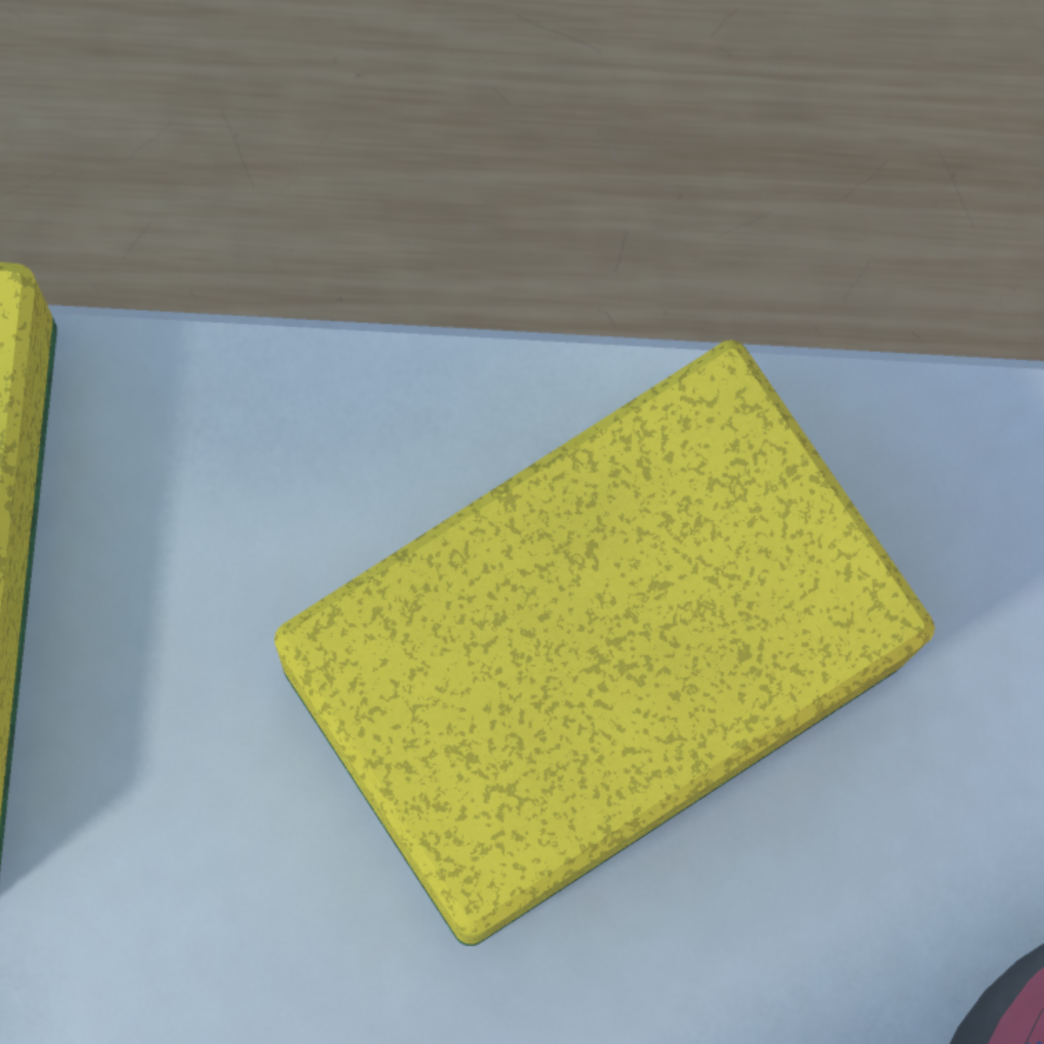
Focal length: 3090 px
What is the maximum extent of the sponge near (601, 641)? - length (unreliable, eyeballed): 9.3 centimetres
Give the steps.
Depth ≈ 49.9 cm
Edge pixels: (362, 795), (839, 485)
Size in pixels = √((839 − 362)² + (795 − 485)²) = 569 px
True size = depth × size in pixels ÷ focal length = 49.9 × 569 ÷ 3090 = 9.2 cm
